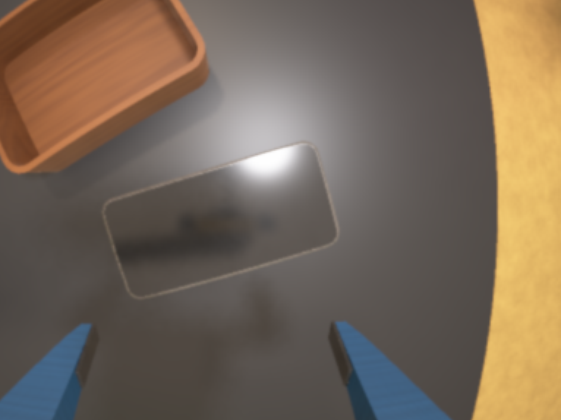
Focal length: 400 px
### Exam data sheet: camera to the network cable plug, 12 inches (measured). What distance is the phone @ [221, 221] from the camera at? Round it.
The phone @ [221, 221] sits about 10 inches away.

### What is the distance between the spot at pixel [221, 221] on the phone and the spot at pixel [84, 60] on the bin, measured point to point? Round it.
approx 6 inches

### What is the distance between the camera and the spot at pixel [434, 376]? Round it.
That's 12 inches.

